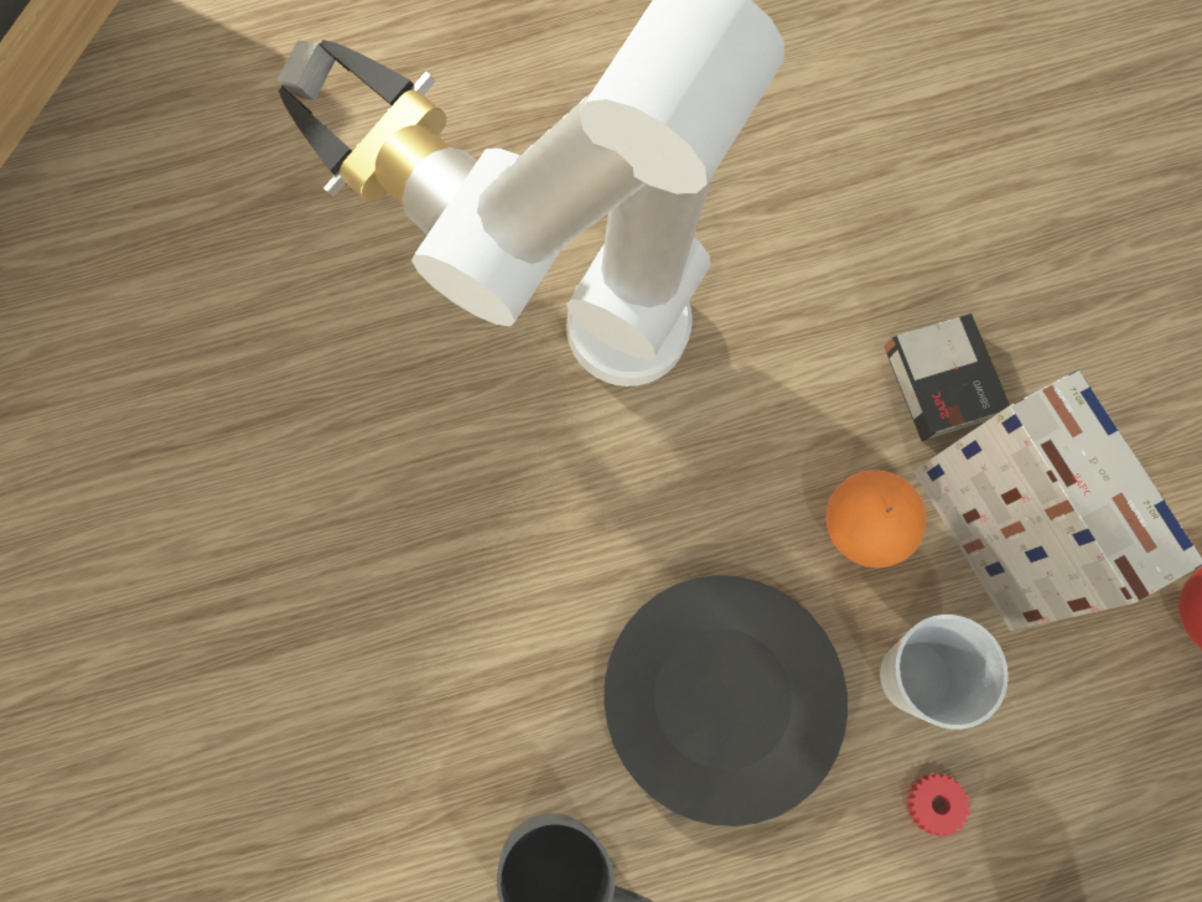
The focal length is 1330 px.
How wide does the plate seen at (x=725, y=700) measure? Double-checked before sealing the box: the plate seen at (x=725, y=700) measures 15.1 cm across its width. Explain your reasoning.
Actual size ≈ 15.1 cm (from the question)
No estimate is needed, so the answer is 15.1 cm.
